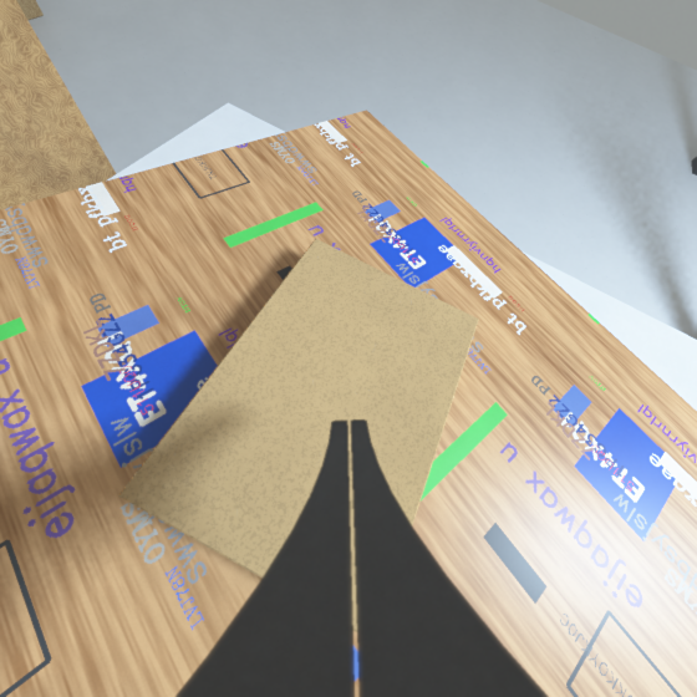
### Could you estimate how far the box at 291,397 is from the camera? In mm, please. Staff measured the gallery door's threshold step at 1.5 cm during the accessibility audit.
The depth is 153 mm.

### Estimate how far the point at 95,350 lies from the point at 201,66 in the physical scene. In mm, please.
My estimate is 2045 mm.

